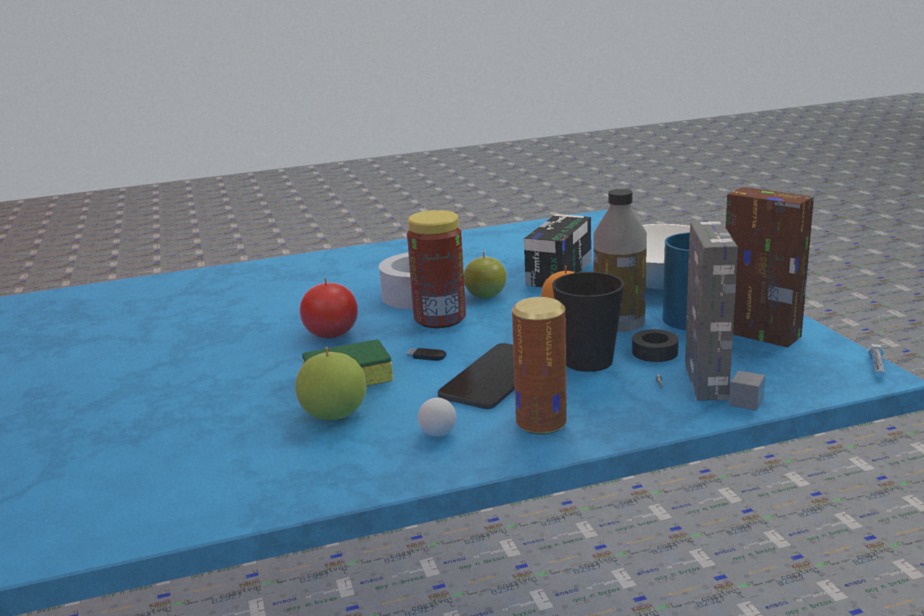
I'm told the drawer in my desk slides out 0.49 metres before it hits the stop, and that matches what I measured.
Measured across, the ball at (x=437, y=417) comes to 0.038 metres.
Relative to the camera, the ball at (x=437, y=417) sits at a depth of 0.939 metres.
